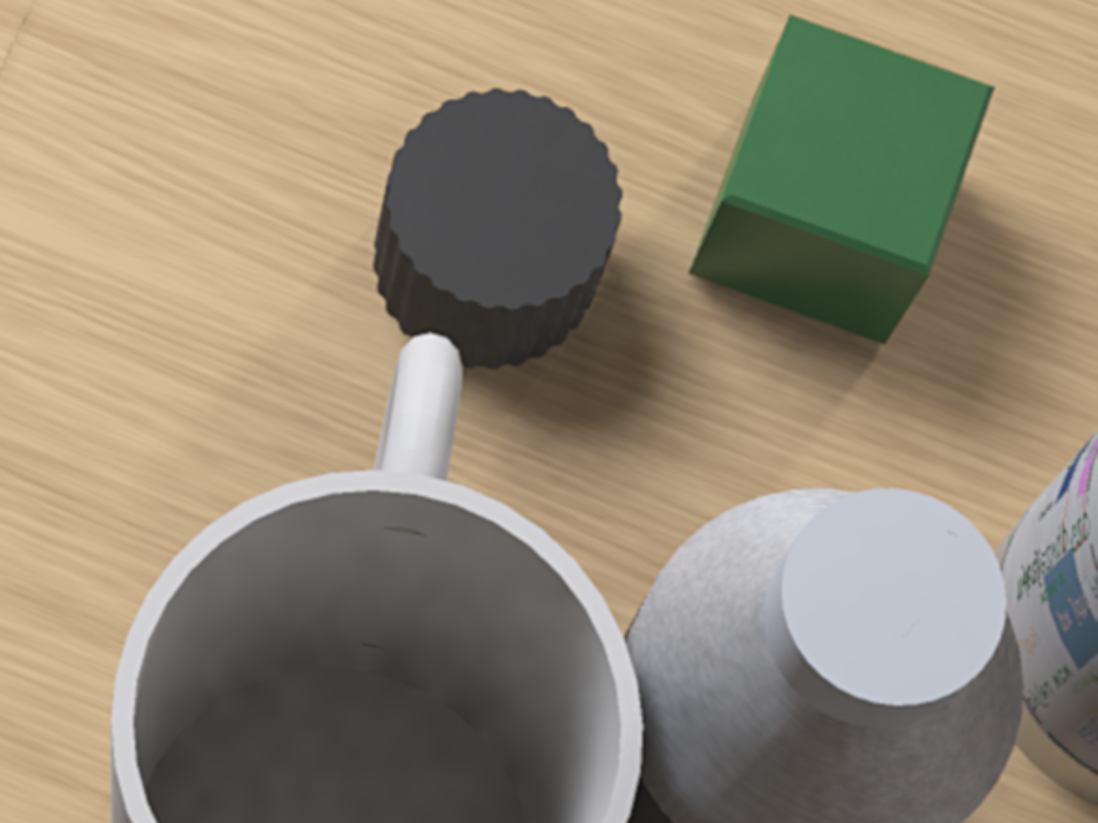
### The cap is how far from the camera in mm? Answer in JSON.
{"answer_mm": 593}

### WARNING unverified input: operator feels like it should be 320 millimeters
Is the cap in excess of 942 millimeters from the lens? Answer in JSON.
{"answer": false}

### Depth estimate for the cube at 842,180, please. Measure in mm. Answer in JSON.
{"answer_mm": 589}

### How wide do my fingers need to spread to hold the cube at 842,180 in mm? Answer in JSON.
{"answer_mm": 38}

